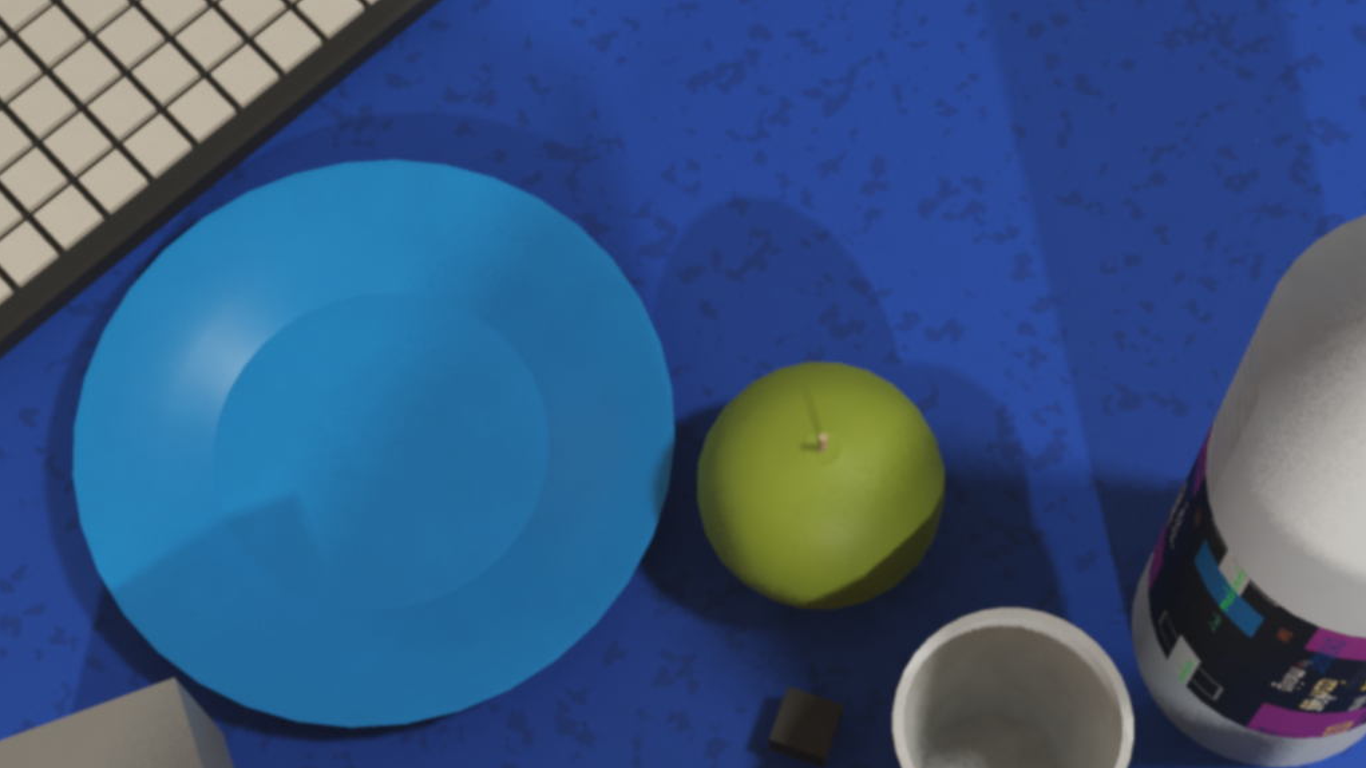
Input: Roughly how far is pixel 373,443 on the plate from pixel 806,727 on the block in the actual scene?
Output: ~17.1 centimetres
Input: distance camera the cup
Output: ~82.8 centimetres
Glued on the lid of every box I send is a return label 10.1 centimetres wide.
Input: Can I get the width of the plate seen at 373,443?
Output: ~19.2 centimetres
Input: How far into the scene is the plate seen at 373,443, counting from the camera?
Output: ~86.1 centimetres
